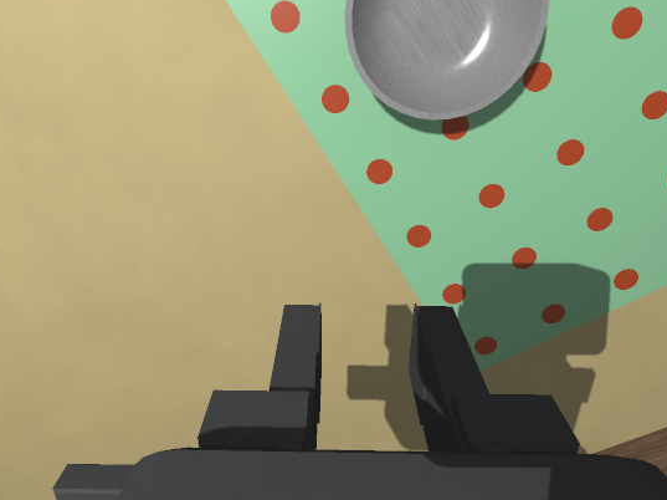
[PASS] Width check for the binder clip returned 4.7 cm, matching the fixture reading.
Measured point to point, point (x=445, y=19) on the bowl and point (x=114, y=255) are 21.6 cm apart.
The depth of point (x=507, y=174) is 24.5 cm.
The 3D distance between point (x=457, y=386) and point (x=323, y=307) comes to 18.2 cm.
